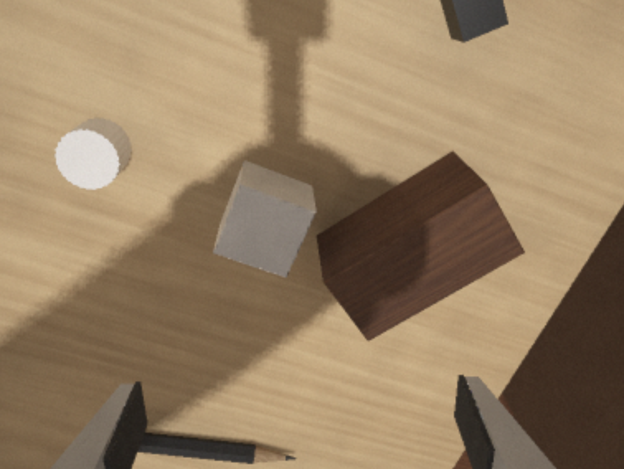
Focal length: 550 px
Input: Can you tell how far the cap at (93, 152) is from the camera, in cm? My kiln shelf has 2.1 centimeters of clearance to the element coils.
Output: 22.2
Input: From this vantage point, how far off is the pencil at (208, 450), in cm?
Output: 30.8
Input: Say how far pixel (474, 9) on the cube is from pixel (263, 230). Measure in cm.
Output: 11.9
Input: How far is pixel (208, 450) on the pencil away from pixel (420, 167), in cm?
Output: 19.2
